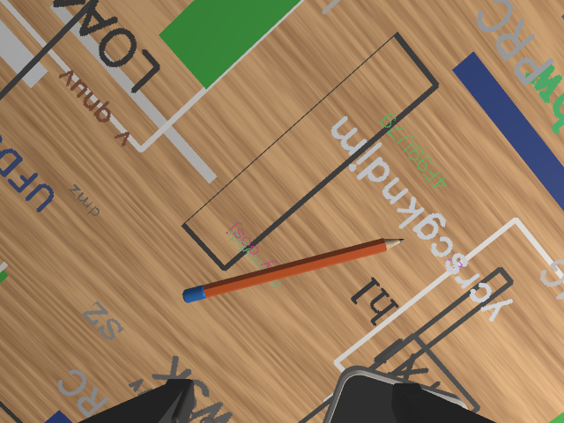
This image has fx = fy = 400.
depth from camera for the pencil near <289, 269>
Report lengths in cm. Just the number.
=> 21.6
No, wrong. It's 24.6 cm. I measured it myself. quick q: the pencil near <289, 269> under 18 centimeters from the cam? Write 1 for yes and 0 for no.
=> 0
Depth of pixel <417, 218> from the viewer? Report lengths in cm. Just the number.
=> 24.8
